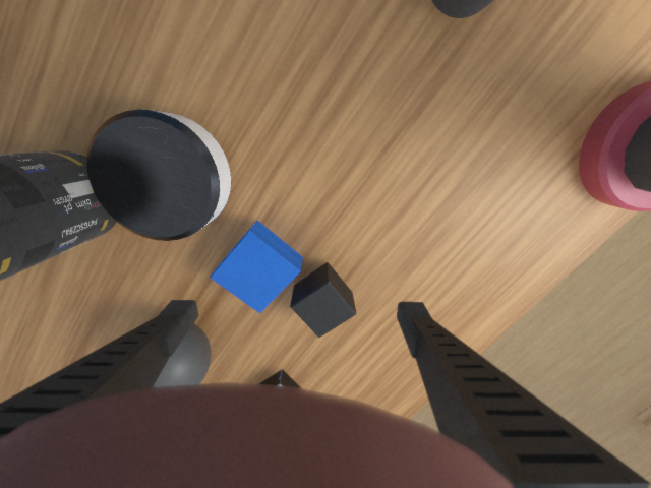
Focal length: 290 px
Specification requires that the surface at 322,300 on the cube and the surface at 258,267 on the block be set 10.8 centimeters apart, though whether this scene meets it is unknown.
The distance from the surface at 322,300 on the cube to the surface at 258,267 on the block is 5.3 centimeters.
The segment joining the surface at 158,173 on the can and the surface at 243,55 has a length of 9.7 centimeters.
